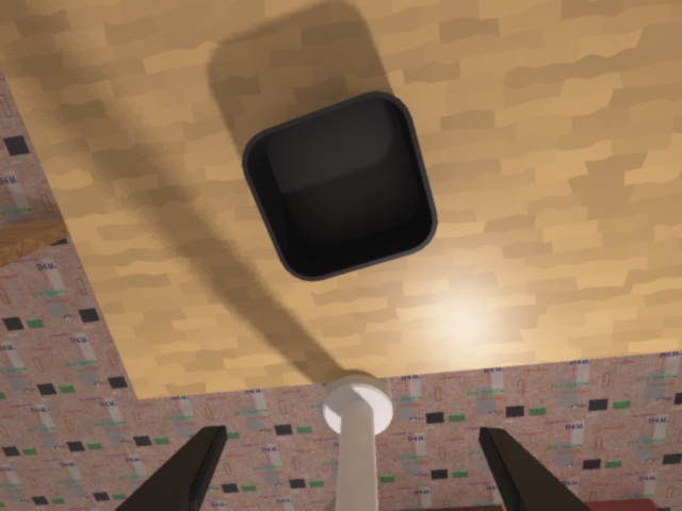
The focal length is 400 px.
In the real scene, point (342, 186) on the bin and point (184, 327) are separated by 26.7 cm, point to point.
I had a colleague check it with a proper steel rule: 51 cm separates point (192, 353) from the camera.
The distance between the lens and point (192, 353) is 51 cm.
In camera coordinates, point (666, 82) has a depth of 37.2 cm.
